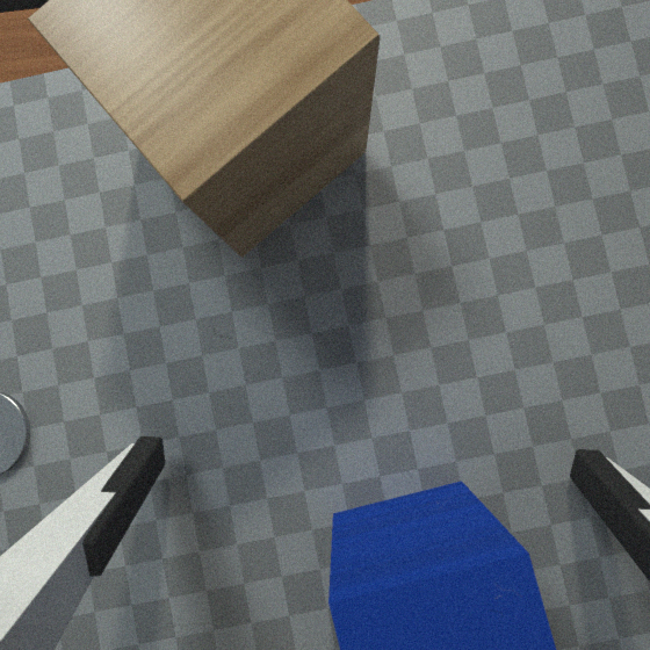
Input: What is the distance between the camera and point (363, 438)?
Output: 119 mm
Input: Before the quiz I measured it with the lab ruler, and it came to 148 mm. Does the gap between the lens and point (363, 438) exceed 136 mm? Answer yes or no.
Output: yes
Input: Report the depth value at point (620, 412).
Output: 145 mm
